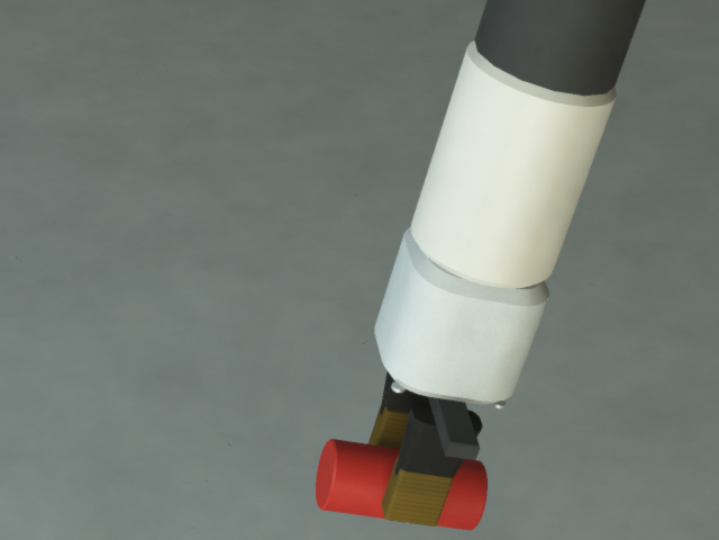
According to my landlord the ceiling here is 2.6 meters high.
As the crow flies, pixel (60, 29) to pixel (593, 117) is 0.97 meters.
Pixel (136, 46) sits 1.46 meters from the camera.
